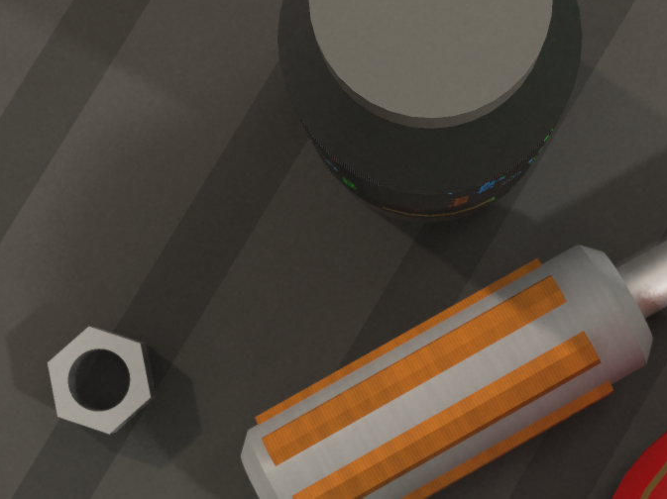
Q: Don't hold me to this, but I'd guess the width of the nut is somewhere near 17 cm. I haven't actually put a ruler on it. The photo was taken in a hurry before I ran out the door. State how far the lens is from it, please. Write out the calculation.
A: True span ≈ 1.7 cm
Endpoints: (53, 389), (150, 370)
Span in the image = √((150 - 53)² + (389 - 370)²) = 99 px
Focal length ≈ 2220 px
Depth = focal length · true span / span in the image = 2220 · 1.7 / 99 = 38.1 cm
